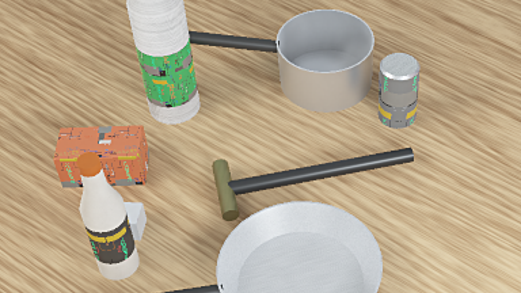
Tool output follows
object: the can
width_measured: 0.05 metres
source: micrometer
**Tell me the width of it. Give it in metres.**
0.05 metres

